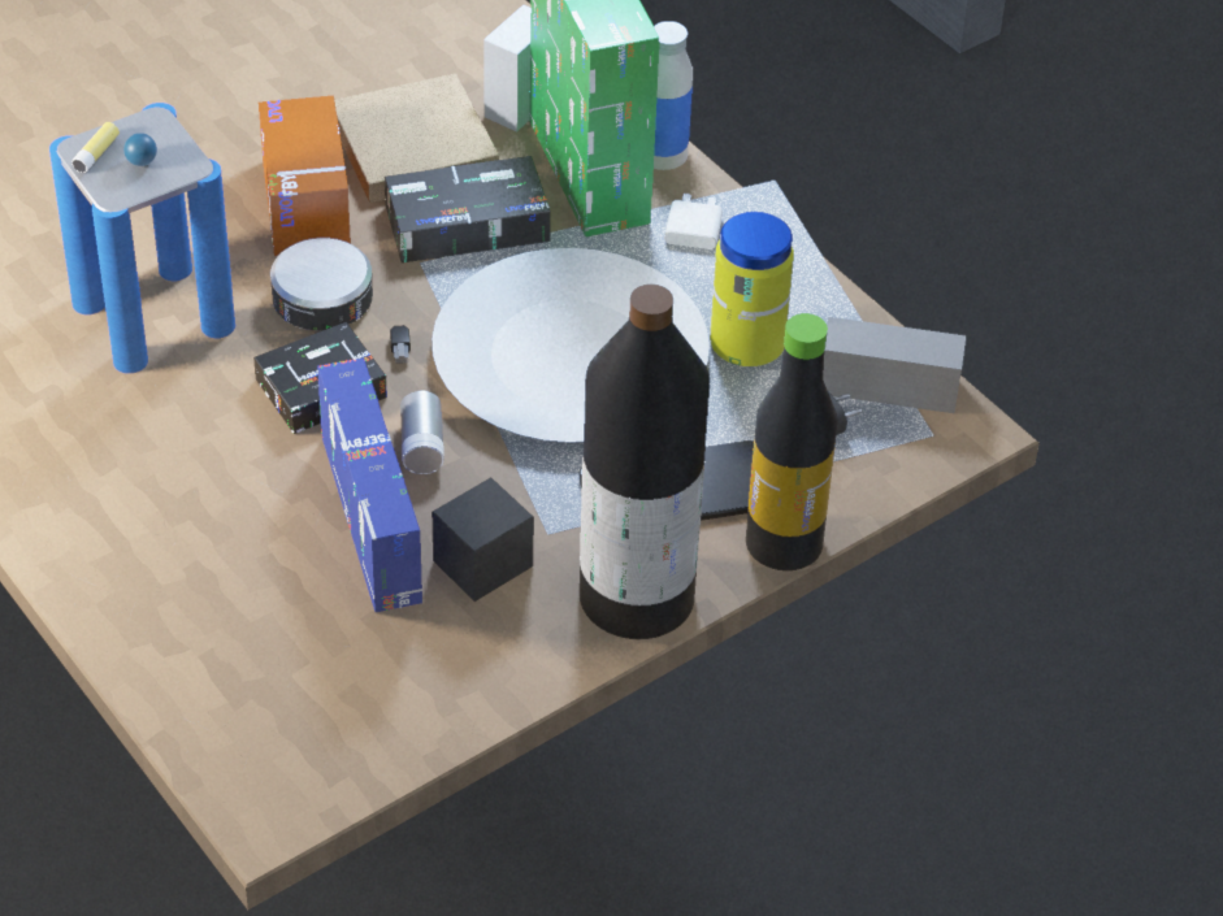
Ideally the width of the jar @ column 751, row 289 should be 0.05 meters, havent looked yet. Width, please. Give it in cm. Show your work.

Distance ~ 226.5 cm
Endpoints: (714, 286), (789, 291)
Size in pixels = sqrt((789 - 714)**2 + (291 - 286)**2) = 75 px
Focal length ~ 2820 px
Physical size = distance * size in pixels / focal length = 226.5 * 75 / 2820 = 6.0 cm
